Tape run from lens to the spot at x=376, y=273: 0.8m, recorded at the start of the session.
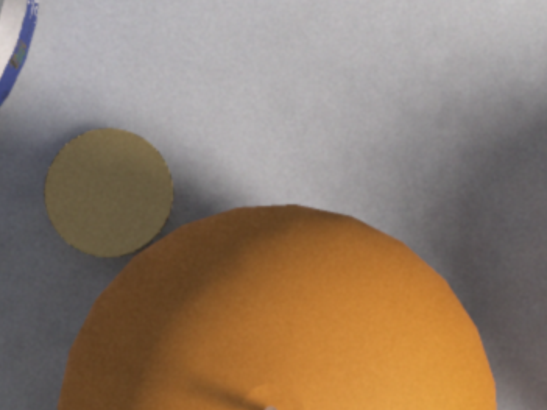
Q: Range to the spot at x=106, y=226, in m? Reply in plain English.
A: The depth is 0.848m.
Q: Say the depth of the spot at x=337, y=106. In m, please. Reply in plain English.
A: That's 0.85m.
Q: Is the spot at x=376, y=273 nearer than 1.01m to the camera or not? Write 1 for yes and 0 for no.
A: 1
